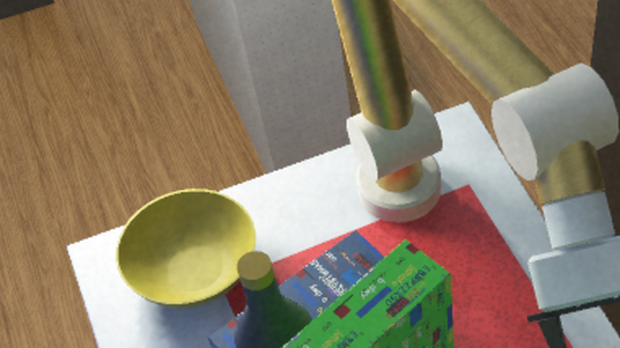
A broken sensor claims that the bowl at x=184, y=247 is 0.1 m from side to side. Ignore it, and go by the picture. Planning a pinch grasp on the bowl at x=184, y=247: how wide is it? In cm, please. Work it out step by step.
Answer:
Distance from the camera ≈ 128.1 cm
Edges: (116, 247), (254, 247)
Size in the image = 254 - 116 = 138 px
Focal length ≈ 1100 px
Physical size = distance from the camera · size in the image / focal length = 128.1 · 138 / 1100 = 16.1 cm
